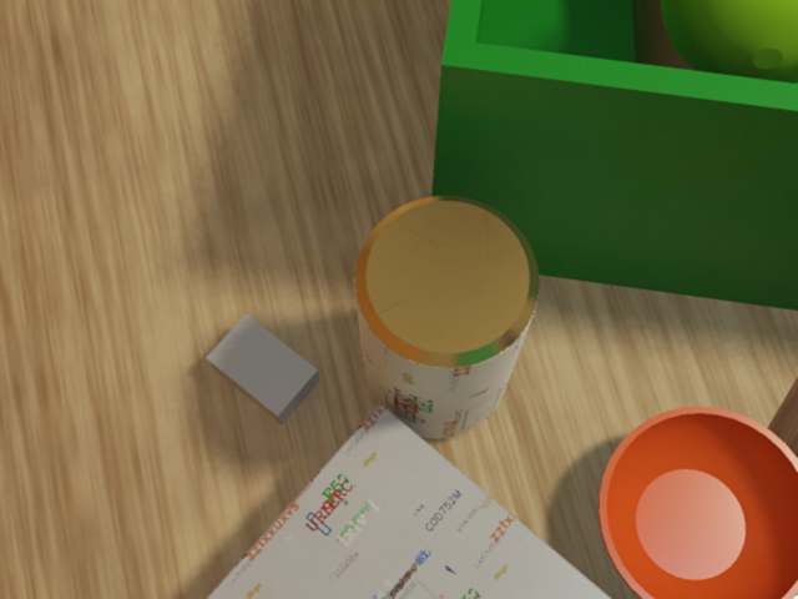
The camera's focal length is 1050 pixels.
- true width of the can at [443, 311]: 63 millimetres
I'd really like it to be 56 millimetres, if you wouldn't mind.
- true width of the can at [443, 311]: 63 millimetres
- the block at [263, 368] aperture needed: 28 millimetres
